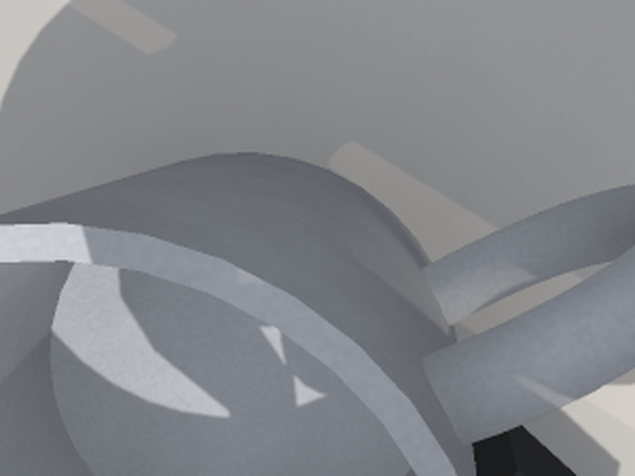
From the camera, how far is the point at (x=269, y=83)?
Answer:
6.7 inches
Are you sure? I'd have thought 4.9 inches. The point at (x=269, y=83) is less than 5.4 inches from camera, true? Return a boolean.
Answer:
false
